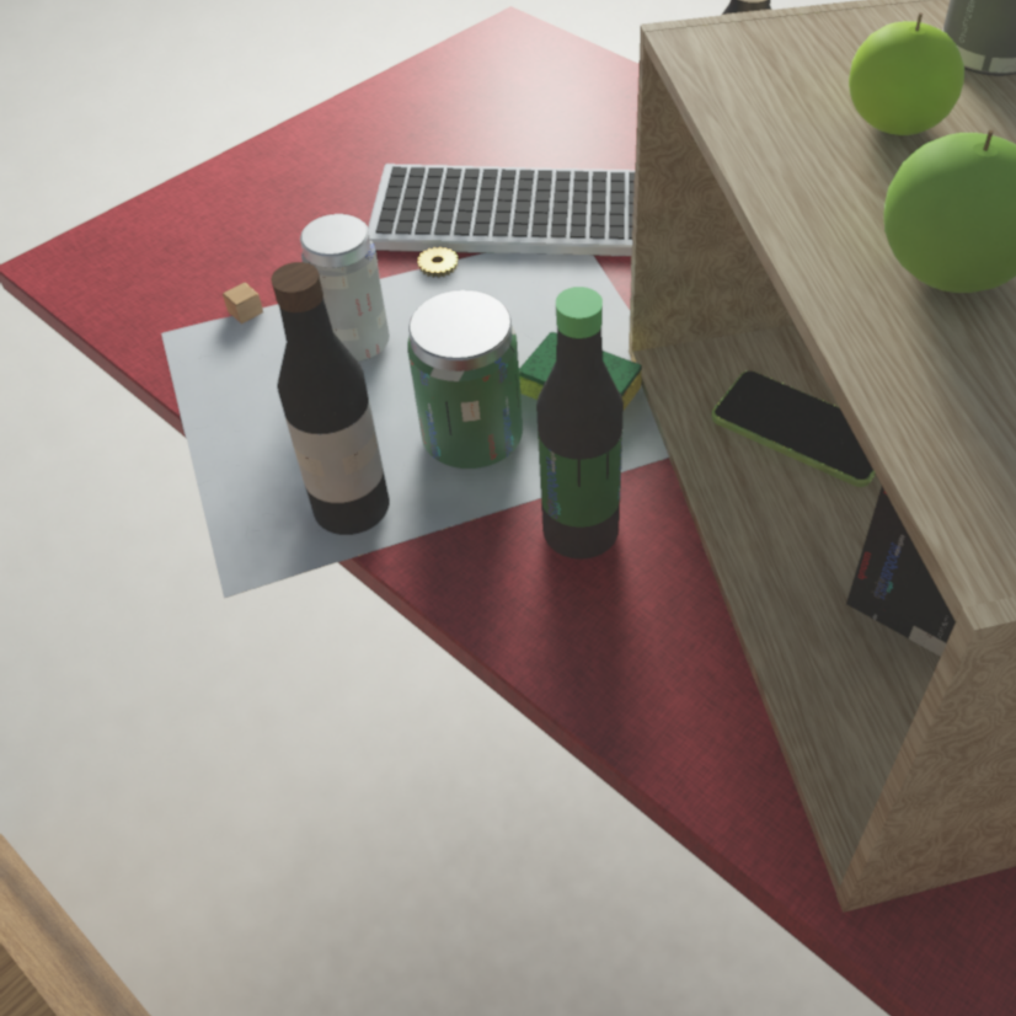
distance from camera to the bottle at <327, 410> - 76.1 centimeters.
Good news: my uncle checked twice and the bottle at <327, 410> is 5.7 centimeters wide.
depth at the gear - 106.8 centimeters.
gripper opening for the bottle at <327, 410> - 5.7 centimeters.
